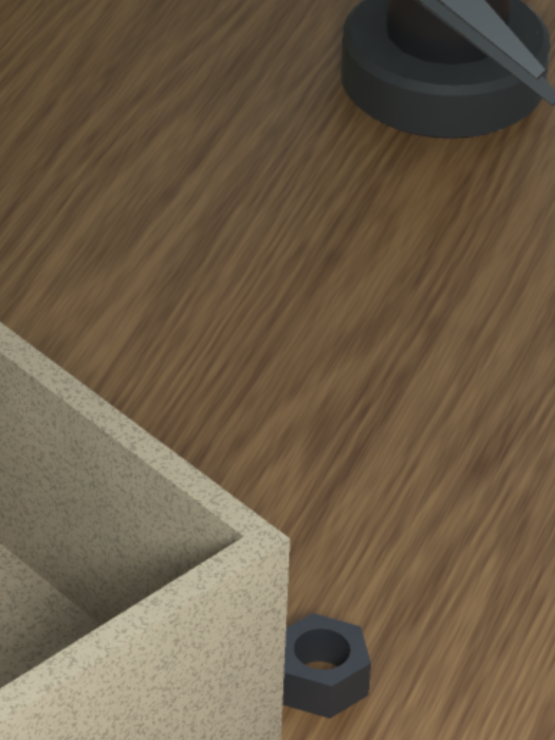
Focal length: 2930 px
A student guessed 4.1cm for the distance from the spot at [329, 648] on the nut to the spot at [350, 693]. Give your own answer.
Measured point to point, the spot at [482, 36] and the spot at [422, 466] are 23.7cm apart.
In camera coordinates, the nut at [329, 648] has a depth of 128.4cm.
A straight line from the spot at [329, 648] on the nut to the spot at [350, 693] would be 2.8cm long.
